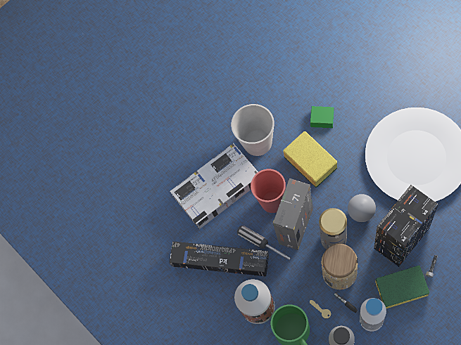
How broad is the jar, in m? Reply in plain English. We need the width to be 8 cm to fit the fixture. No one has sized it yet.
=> Around 0.07m across.
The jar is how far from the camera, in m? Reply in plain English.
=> 1.51m or so.
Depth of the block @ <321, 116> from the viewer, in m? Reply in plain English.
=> It's roughly 1.7m from the lens.
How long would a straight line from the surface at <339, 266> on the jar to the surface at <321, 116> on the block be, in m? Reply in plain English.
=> About 0.36m, straight-line.
